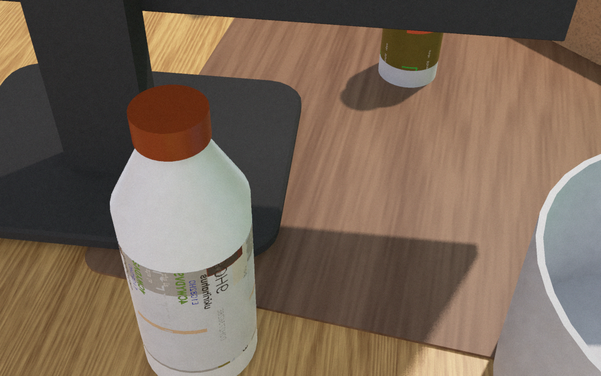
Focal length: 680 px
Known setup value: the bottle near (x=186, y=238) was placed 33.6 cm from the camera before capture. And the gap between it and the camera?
33.6 cm

